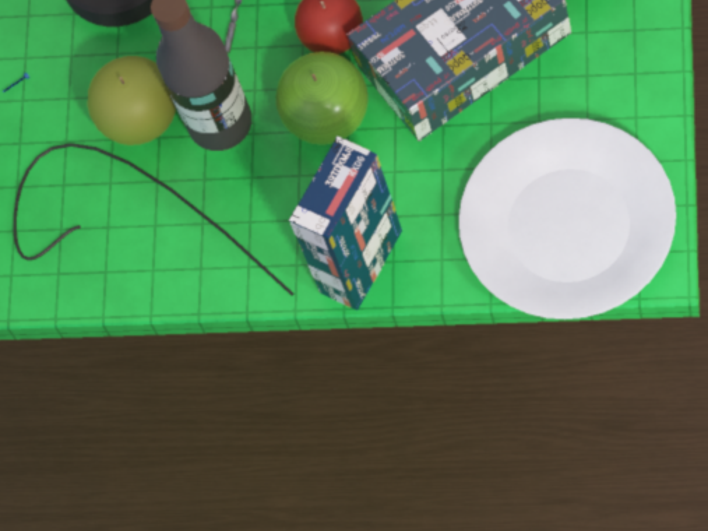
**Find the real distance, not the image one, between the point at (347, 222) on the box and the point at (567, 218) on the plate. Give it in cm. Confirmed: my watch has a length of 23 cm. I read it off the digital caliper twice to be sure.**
23

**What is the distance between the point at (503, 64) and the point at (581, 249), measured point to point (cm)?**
18

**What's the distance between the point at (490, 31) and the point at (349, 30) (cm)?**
13

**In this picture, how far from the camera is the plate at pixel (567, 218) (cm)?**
267

